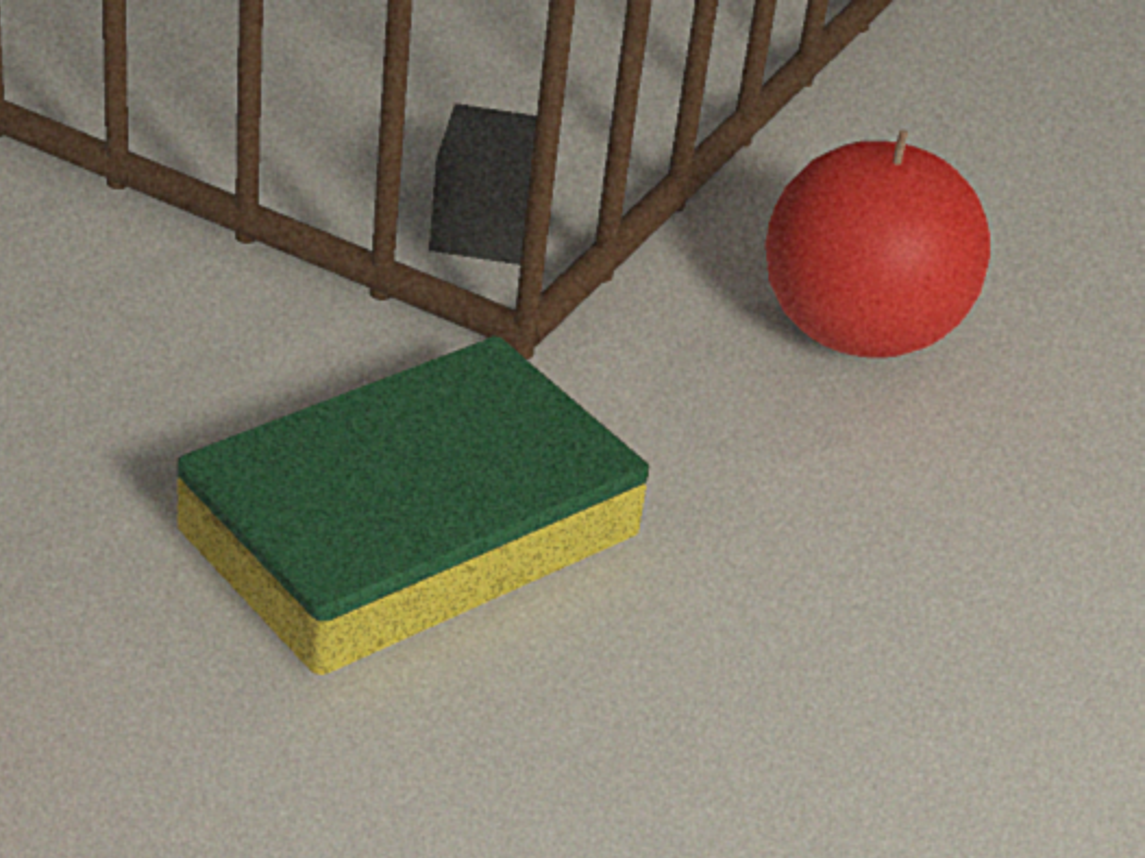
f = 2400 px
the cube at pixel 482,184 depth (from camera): 72 centimetres
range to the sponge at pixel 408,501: 61 centimetres
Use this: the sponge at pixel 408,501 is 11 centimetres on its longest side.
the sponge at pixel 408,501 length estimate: 11 centimetres
